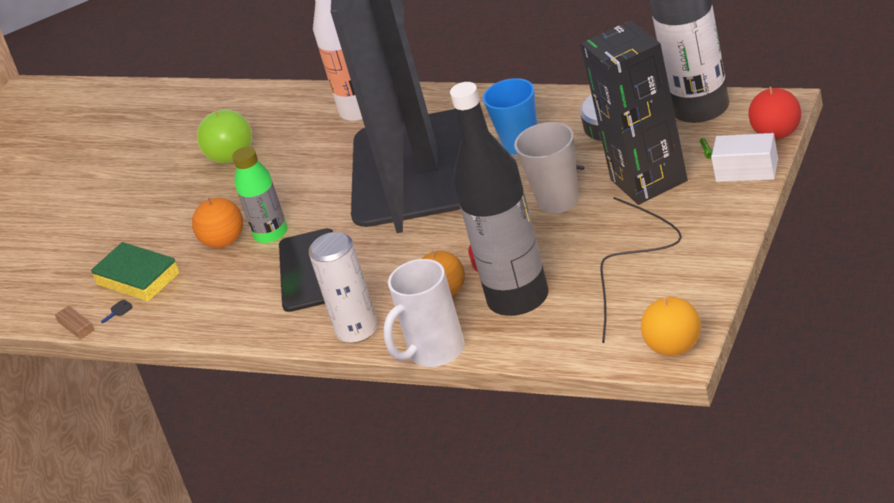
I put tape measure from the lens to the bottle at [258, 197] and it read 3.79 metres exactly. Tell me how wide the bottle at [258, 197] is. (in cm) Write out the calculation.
Distance = 379.0 cm, as given
Edges: (240, 200), (274, 188)
Span in pixels = sqrt((274 - 240)^2 + (200 - 188)^2) = 36 px
Focal length ≈ 2270 px
Physical span = distance * span in pixels / focal length = 379.0 * 36 / 2270 = 6.0 cm
